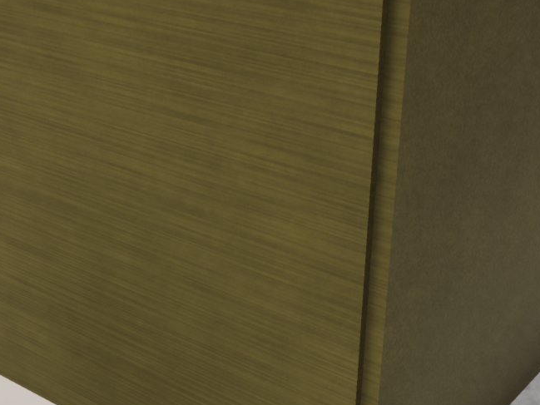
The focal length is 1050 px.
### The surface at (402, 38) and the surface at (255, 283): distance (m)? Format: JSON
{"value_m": 0.106}

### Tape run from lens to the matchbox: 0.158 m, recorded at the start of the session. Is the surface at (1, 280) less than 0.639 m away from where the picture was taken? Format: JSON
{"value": true}

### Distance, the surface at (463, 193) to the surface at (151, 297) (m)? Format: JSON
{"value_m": 0.123}

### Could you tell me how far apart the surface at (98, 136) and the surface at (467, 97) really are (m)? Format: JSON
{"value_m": 0.133}

